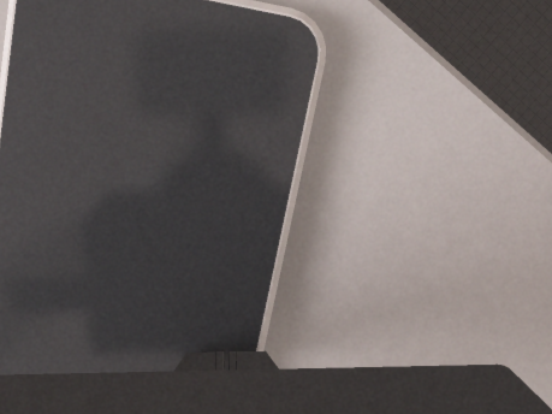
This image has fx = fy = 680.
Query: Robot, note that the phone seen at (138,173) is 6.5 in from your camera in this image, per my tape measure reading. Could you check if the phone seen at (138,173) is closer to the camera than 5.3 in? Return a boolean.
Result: false
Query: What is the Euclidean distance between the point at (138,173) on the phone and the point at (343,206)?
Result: 2.1 in
